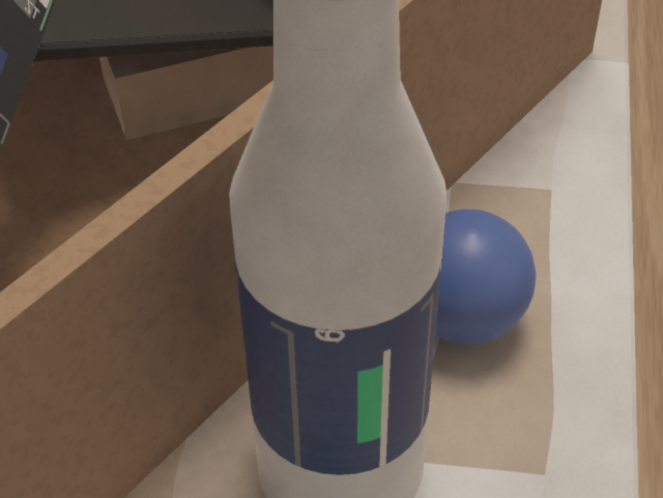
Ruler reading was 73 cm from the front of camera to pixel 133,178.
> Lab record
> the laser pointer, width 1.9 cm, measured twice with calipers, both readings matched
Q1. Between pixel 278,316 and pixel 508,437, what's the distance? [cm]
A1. 19.6 cm

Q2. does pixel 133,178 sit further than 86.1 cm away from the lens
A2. no

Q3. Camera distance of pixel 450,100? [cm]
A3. 66.9 cm

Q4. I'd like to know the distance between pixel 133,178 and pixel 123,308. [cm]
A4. 23.2 cm

